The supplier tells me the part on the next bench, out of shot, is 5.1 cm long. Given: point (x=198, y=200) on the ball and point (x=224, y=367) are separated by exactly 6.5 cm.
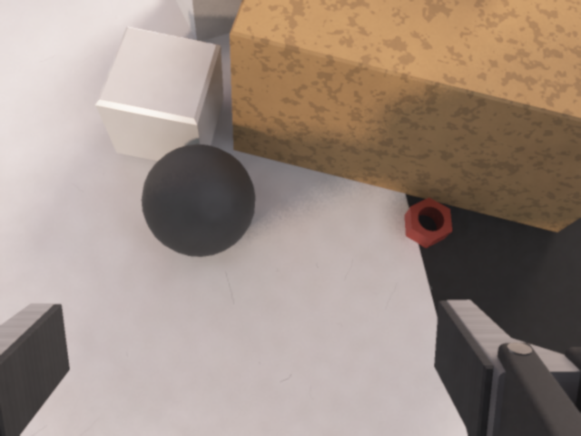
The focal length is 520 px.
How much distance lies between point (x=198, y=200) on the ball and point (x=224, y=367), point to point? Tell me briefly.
Based on your figure, 6.5 cm.
